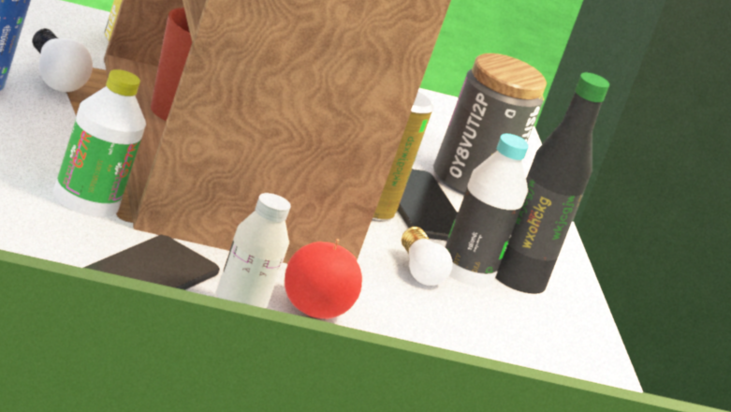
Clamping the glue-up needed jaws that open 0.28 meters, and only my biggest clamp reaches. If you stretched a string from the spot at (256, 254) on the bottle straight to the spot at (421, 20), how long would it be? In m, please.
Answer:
0.28
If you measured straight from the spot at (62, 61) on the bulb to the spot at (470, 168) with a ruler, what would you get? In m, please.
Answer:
0.45
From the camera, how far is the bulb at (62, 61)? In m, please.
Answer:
3.41
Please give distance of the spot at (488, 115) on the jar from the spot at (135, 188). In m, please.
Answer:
0.43
